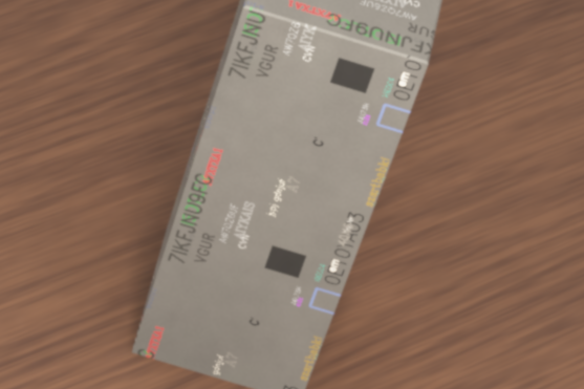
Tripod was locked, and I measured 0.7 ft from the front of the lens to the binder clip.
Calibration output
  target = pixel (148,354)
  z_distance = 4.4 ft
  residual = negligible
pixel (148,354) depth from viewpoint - 4.4 ft
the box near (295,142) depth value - 4.1 ft
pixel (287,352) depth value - 4.4 ft
